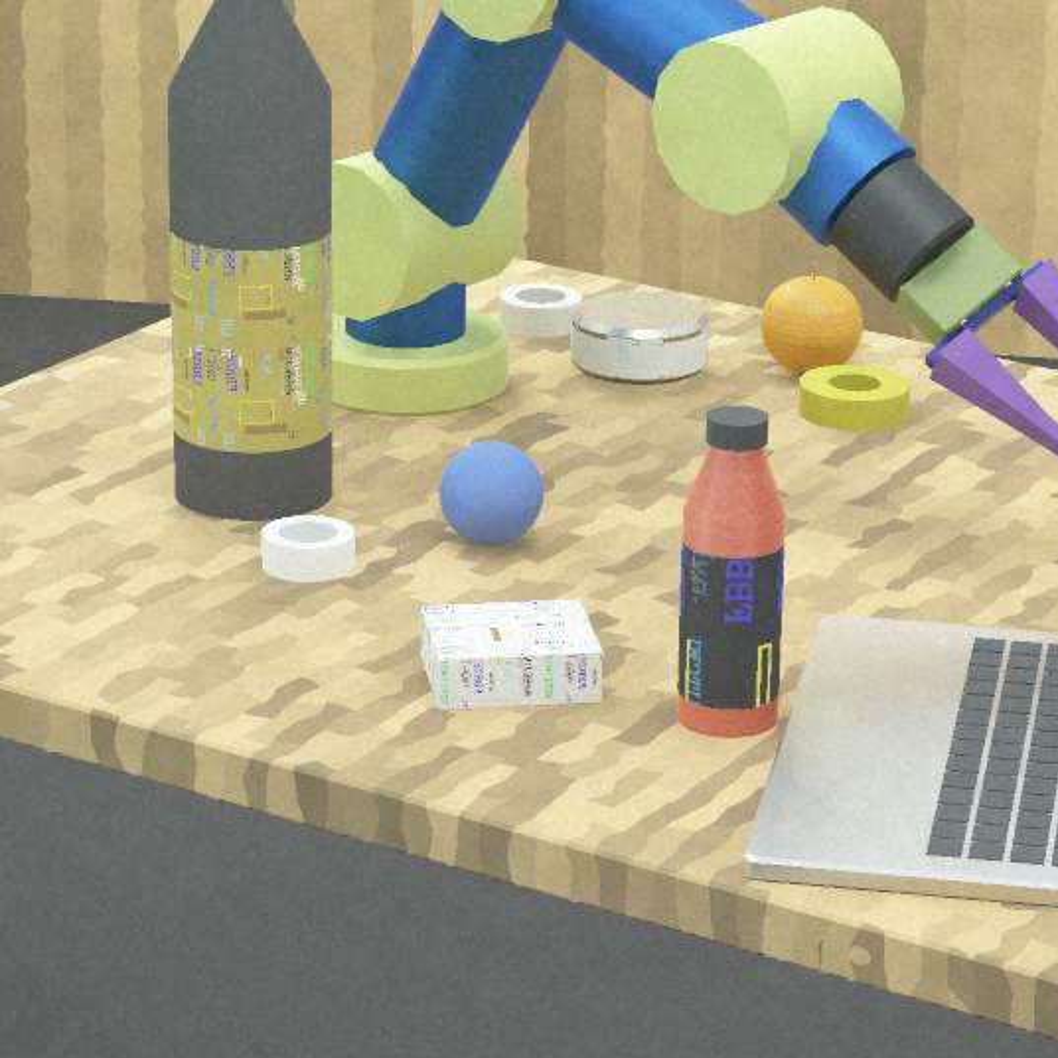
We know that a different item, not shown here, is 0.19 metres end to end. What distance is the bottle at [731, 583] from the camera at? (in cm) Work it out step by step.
Actual size ≈ 16.4 cm
Edges: (727, 737), (737, 406)
Size in pixels = sqrt((737 - 727)^2 + (737 - 406)^2) = 331 px
Focal length ≈ 4160 px
Depth = focal length * actual size / size in pixels = 4160 * 16.4 / 331 = 206.1 cm
